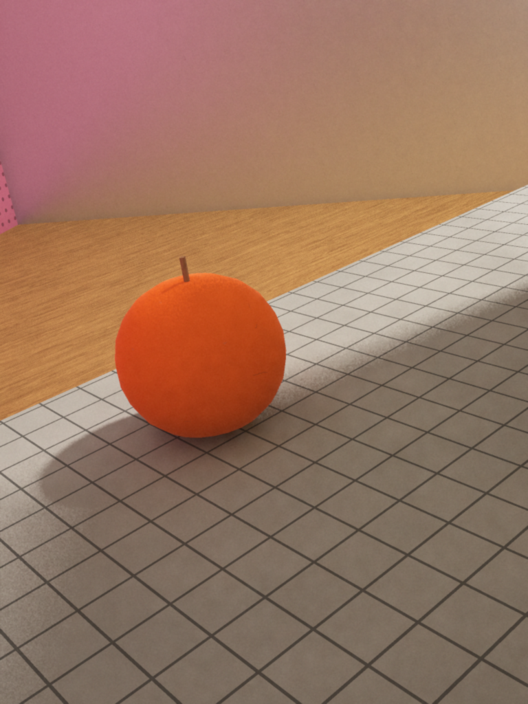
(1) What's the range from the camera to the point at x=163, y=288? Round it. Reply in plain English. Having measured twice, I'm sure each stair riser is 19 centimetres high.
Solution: The depth of the point at x=163, y=288 is 33 centimetres.
